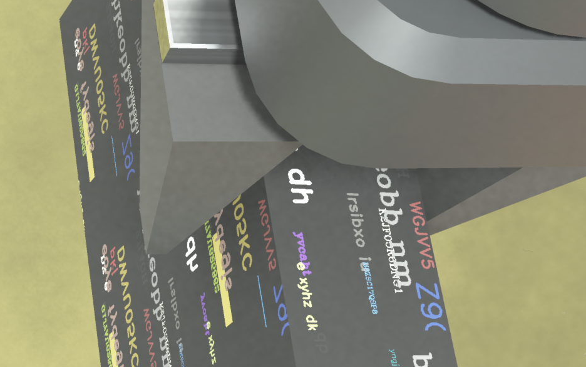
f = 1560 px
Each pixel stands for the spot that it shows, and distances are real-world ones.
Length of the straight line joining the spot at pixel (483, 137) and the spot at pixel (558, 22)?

2.7 cm

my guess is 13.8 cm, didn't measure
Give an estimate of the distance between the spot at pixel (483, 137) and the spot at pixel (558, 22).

2.7 cm

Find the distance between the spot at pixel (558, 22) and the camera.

21.6 cm

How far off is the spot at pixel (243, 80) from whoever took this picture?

25.3 cm

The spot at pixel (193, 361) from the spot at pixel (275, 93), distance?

11.1 cm

